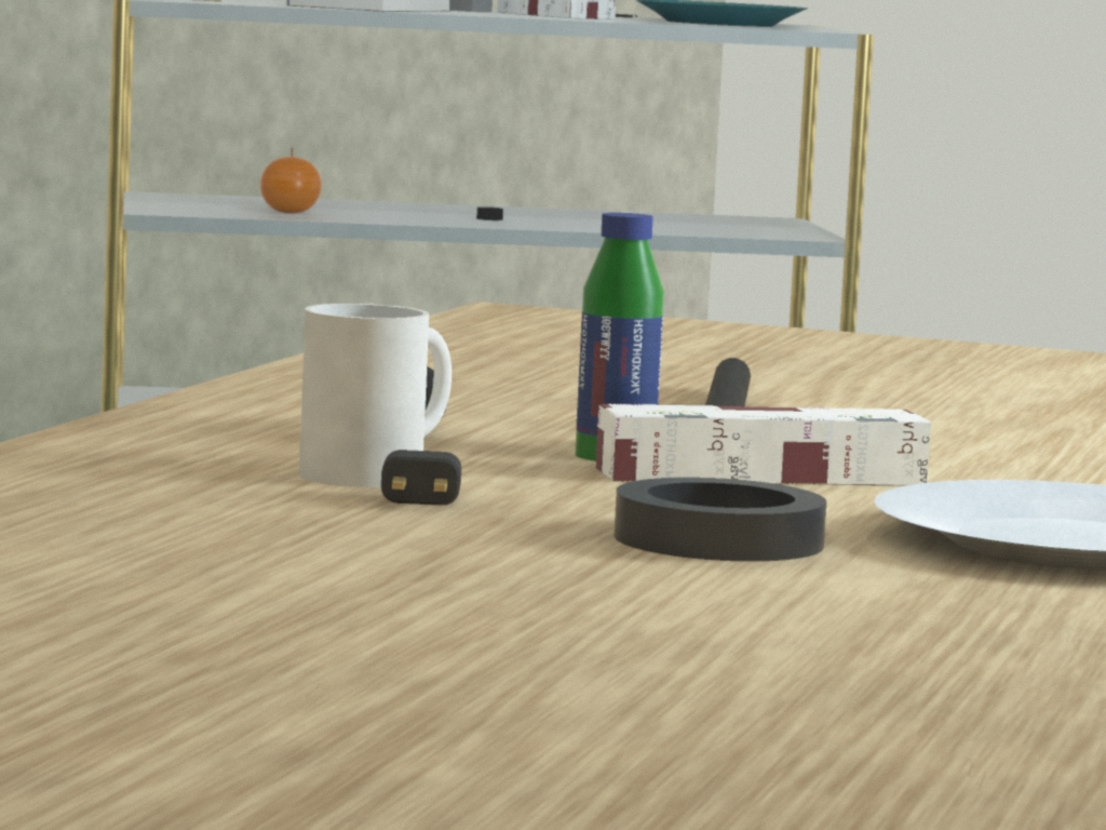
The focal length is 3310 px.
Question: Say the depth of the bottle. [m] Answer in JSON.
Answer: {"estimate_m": 1.92}

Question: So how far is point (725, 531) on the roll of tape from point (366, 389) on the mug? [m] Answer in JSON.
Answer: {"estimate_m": 0.25}

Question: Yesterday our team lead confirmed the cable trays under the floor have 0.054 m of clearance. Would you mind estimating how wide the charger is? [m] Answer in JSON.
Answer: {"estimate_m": 0.03}

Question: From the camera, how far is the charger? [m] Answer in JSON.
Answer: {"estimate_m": 1.76}

